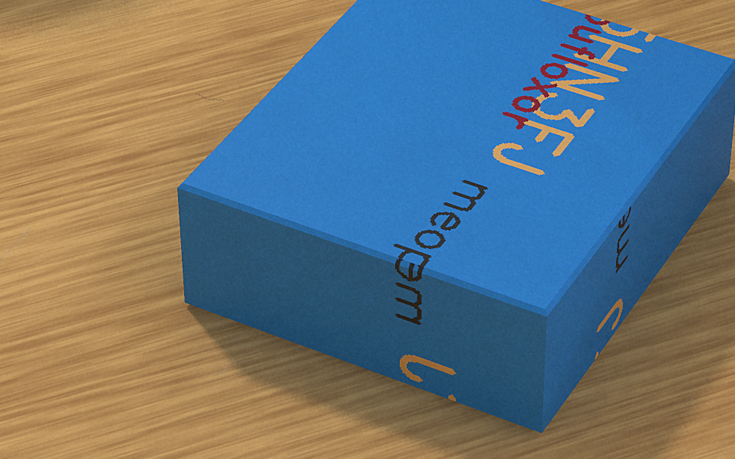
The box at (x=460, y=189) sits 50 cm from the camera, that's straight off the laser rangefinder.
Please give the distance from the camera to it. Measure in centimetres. 50 cm
